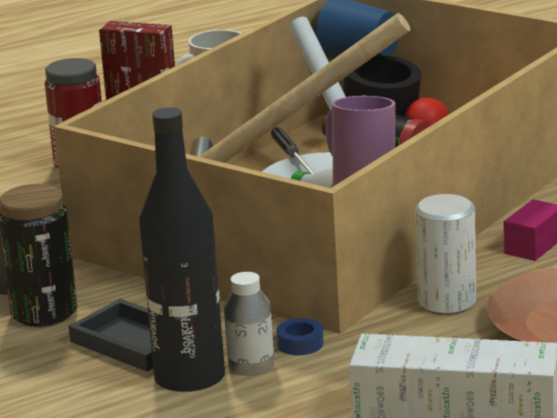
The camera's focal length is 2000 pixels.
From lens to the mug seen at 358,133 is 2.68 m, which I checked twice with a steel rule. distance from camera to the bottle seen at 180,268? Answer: 2.42 m
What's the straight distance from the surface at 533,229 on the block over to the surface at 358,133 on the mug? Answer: 0.28 m
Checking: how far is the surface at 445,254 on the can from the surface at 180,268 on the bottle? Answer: 0.38 m
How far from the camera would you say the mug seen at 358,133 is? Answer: 2.68 m
